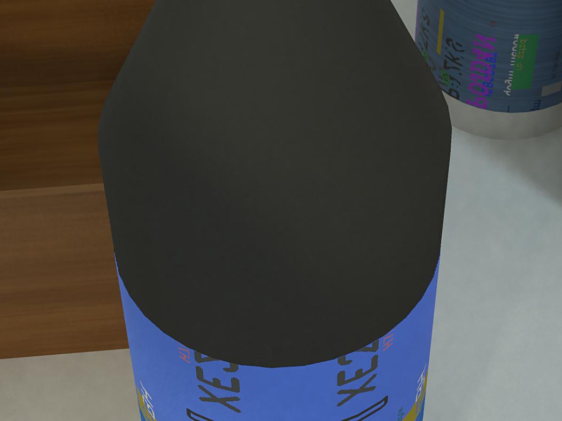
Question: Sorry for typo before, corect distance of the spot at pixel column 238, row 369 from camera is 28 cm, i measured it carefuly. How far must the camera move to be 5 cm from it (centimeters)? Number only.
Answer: 23

